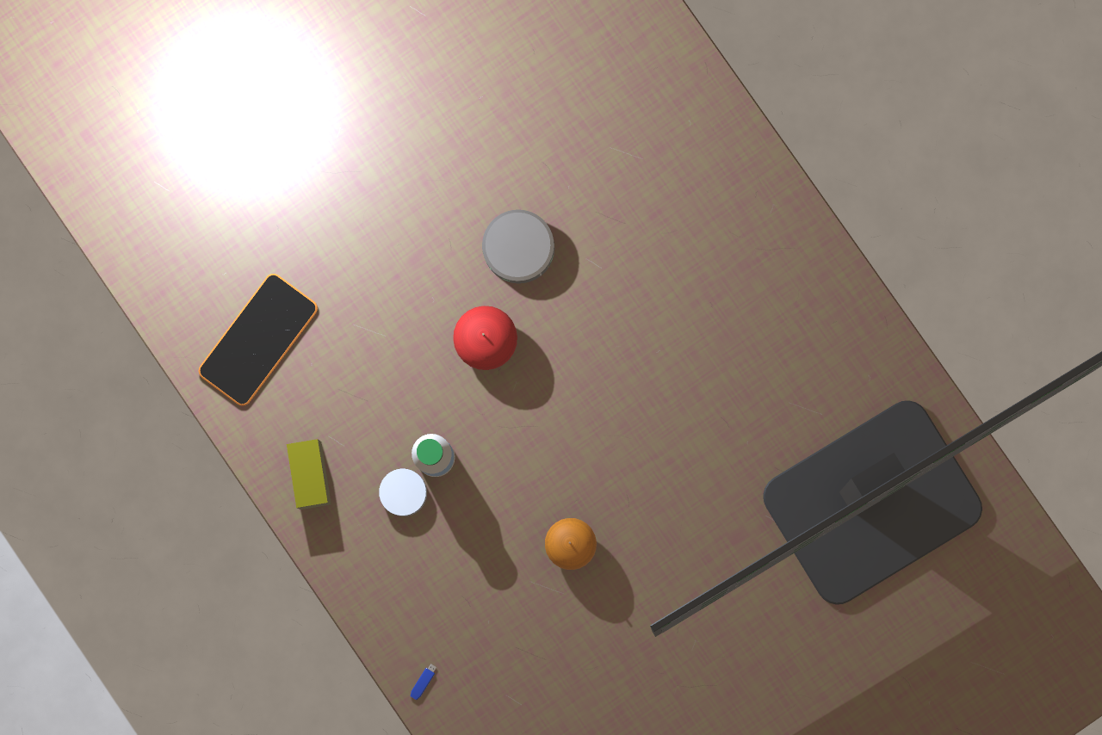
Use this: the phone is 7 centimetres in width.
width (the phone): 7 centimetres
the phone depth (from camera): 385 centimetres
